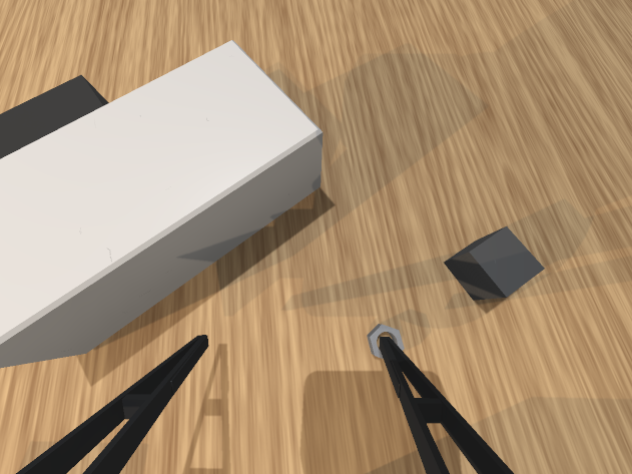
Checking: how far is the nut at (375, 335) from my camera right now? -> 10.4 centimeters
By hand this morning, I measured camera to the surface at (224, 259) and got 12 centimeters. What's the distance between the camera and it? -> 12 centimeters
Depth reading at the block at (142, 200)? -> 8.1 centimeters
